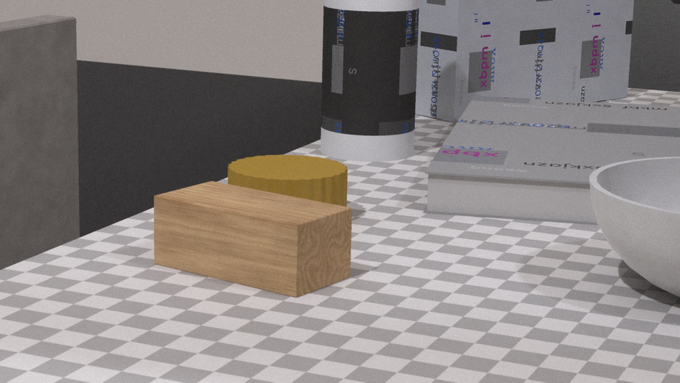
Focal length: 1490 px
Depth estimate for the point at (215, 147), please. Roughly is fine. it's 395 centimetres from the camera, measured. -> 395 centimetres.
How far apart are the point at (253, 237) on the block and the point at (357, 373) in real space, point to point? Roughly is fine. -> About 9 centimetres.
